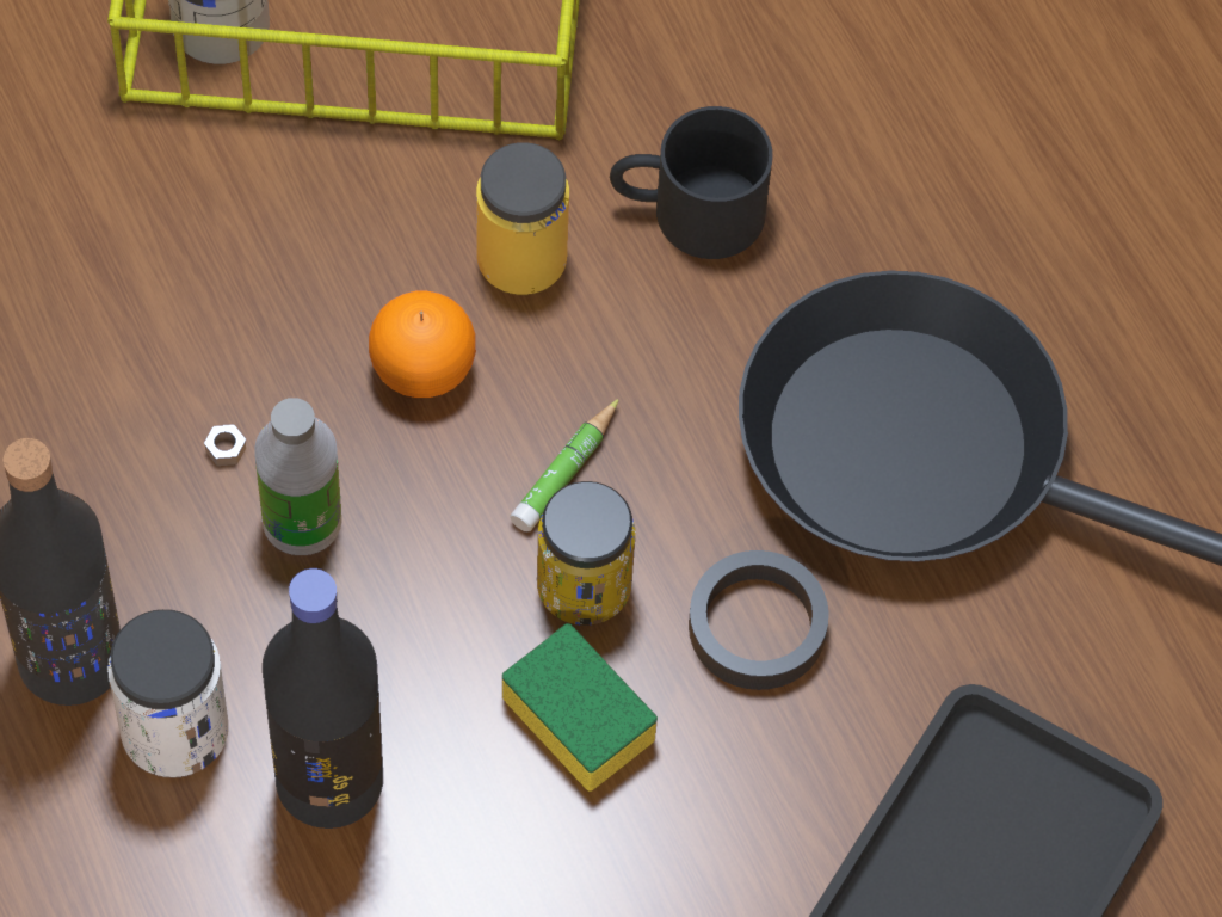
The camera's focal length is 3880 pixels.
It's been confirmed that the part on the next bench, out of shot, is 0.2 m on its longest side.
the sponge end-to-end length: 0.1 m
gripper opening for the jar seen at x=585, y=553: 0.07 m
